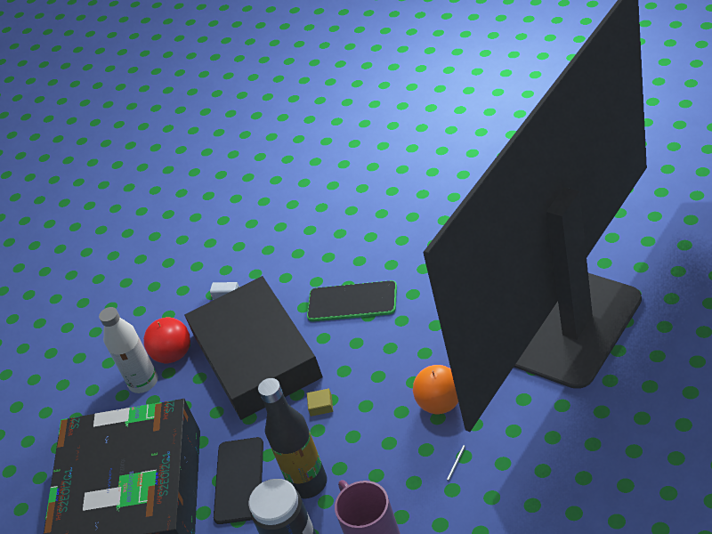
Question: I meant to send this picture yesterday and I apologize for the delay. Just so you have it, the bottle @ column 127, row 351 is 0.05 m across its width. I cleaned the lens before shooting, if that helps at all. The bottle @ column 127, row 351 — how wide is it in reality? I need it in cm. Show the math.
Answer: True size = 5.0 cm (your figure)
There's nothing to calculate: the width is 5.0 cm.
